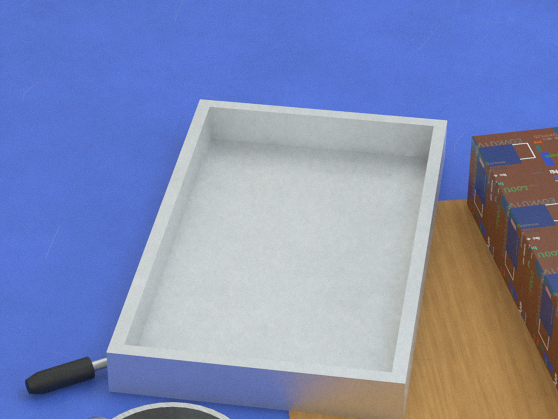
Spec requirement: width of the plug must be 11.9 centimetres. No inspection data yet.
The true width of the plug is 1.2 centimetres.
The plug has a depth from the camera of 98.8 centimetres.
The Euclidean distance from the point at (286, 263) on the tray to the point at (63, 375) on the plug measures 16.1 centimetres.
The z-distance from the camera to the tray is 108 centimetres.
